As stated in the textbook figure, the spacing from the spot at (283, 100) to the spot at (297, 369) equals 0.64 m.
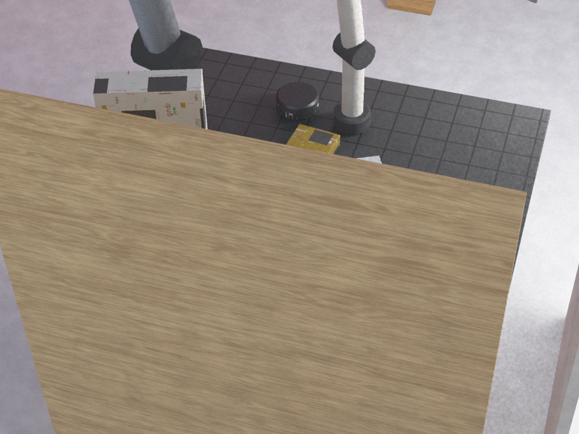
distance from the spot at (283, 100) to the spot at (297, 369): 0.64 m.
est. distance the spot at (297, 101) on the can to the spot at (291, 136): 0.1 m.
